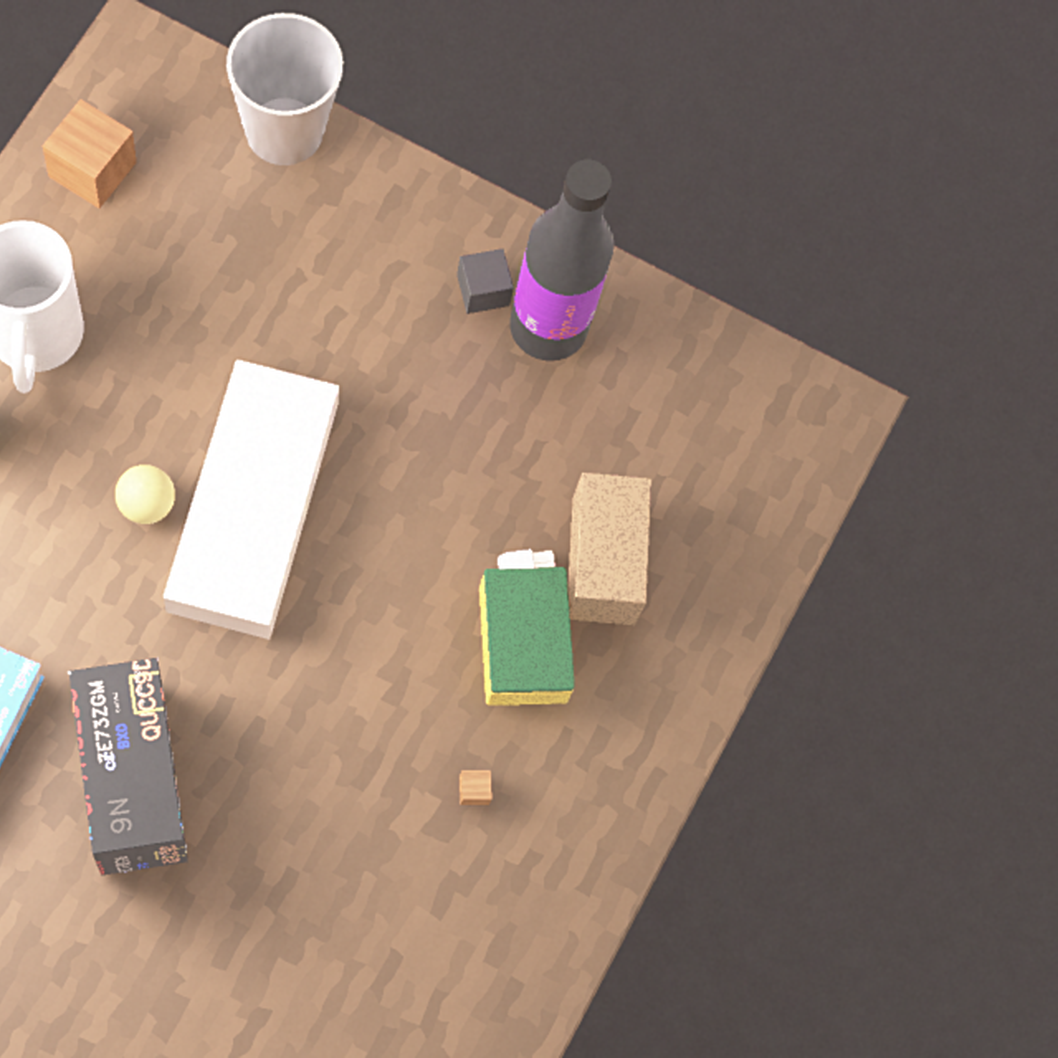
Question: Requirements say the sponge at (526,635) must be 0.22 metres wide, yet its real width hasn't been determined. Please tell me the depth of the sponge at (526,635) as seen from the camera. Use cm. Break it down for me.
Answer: True span ≈ 6.1 cm
Edges: (484, 638), (570, 633)
Span in the image = √((570 − 484)² + (638 − 633)²) = 86 px
Focal length ≈ 2240 px
Depth = focal length × true span ÷ span in the image = 2240 × 6.1 ÷ 86 = 158.9 cm
